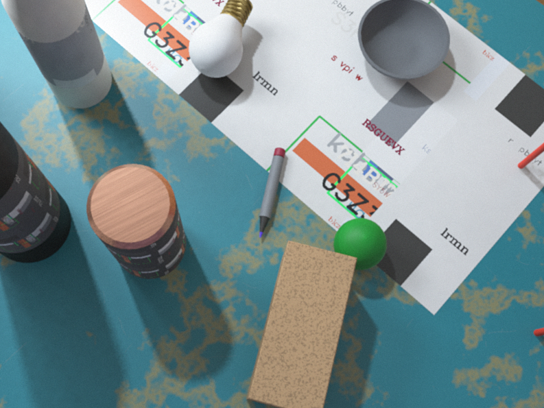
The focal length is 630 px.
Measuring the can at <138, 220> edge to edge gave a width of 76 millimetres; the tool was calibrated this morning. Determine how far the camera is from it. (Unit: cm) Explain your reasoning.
True size = 7.6 cm (as stated)
Edge pixels: (106, 247), (174, 193)
Apparent size = sqrt((174 - 106)^2 + (247 - 193)^2) = 87 px
Distance from the camera = focal length * true size / apparent size = 630 * 7.6 / 87 = 55.0 cm
